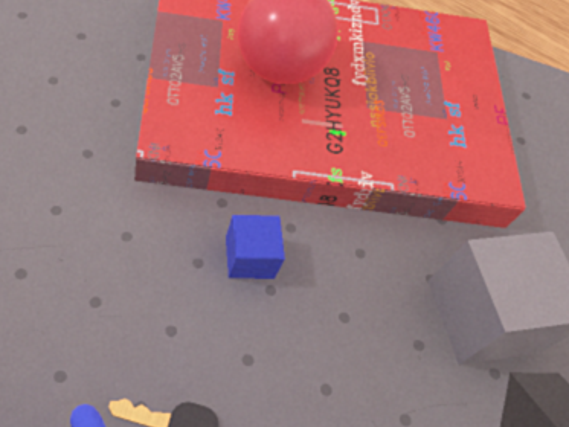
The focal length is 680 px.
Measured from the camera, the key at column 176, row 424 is 12.2 inches away.
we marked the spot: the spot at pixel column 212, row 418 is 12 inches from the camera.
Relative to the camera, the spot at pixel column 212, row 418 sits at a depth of 12 inches.
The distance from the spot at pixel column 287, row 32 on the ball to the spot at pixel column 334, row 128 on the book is 2.5 inches.
